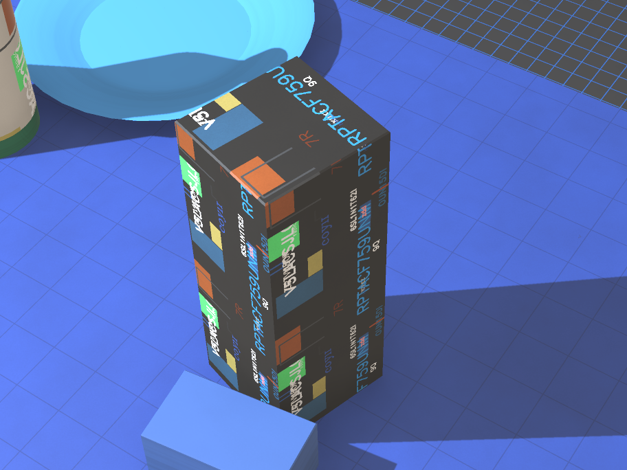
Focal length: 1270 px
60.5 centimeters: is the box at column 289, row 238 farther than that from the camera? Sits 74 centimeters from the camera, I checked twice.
Yep

